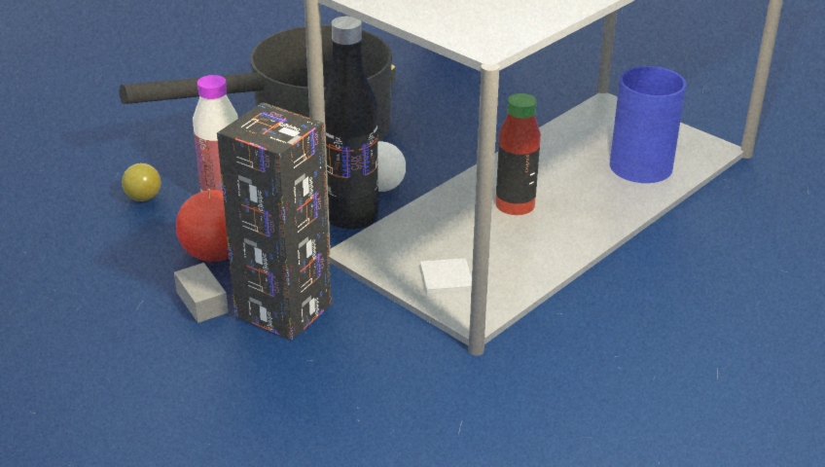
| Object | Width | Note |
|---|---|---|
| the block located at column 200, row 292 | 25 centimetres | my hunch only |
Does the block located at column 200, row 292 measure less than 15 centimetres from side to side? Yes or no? Yes.
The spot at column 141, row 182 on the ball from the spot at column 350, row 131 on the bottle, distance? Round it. Approximately 25 centimetres.
